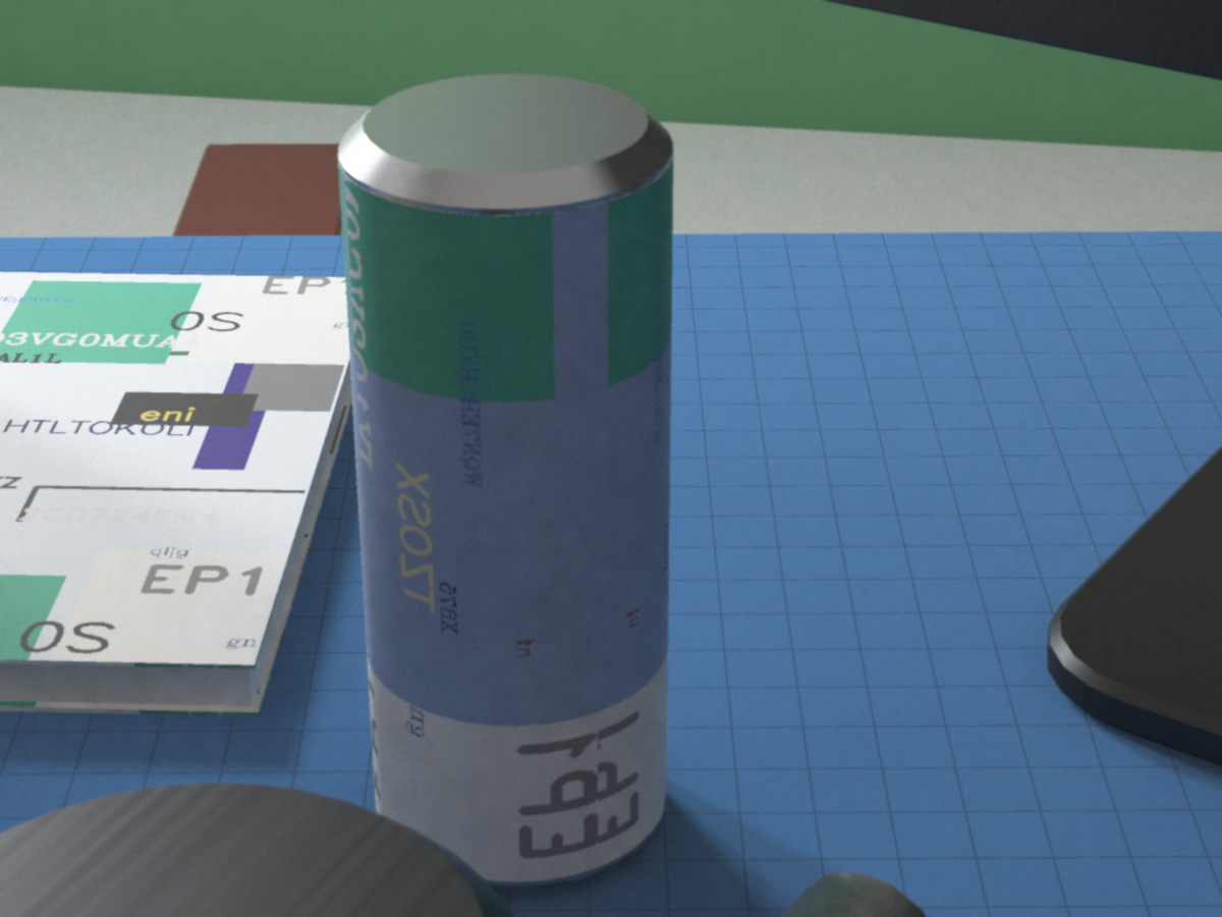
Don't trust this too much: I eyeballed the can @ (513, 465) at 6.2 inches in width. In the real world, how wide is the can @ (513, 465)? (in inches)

About 2 inches.

